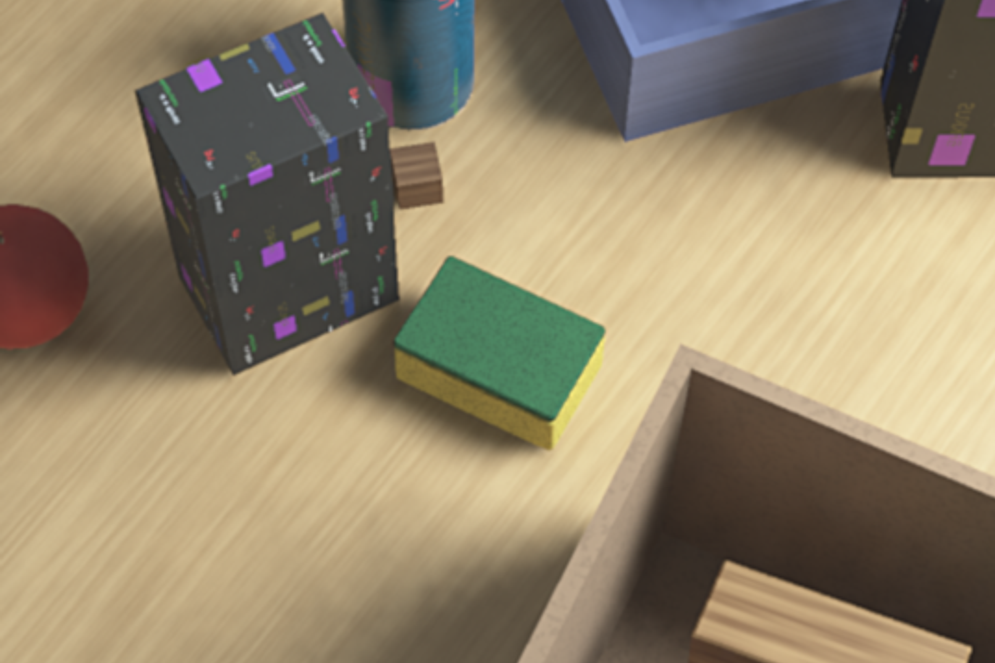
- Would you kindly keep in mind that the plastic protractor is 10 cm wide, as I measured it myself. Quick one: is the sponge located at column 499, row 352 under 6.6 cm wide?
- Nope.
